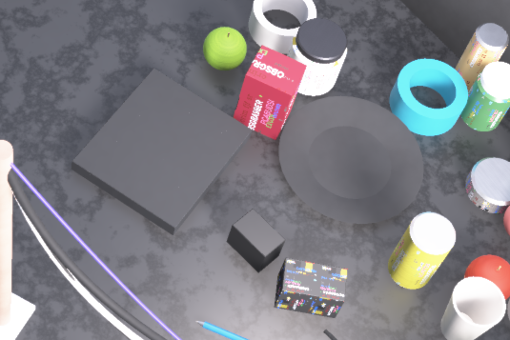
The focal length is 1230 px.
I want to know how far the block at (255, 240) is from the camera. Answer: about 1.73 m
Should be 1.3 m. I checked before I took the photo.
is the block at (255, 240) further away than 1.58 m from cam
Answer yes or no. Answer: no
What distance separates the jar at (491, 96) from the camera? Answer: about 1.41 m
